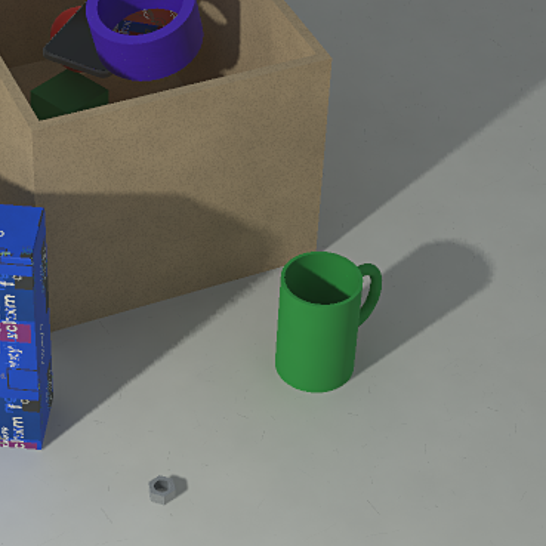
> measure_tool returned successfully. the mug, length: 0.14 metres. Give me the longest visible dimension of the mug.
0.14 metres
